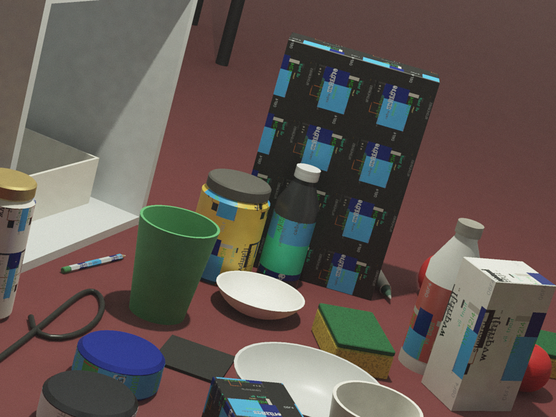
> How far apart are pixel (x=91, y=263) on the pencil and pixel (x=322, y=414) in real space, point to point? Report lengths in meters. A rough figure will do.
Somewhere around 0.4 metres.
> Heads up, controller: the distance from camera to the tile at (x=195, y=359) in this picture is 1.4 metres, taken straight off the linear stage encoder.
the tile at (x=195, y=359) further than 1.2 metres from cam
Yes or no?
yes
